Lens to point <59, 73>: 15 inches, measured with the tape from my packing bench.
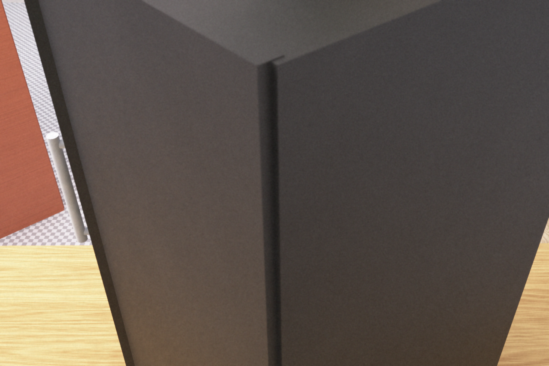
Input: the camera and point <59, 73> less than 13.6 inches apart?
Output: nope
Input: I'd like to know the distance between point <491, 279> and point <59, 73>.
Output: 13.3 inches
